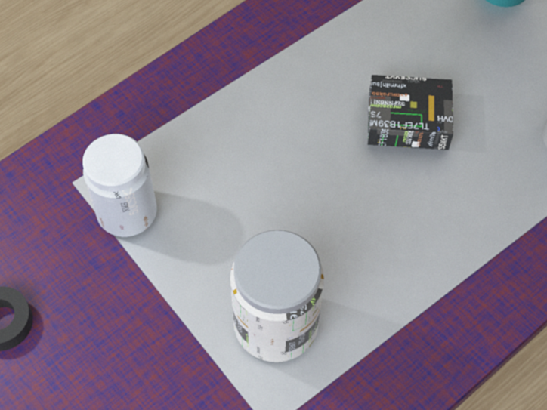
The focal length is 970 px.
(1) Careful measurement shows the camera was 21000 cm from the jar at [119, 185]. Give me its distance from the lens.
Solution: Roughly 89.8 cm. The 21000 cm figure must have the wrong number or unit.
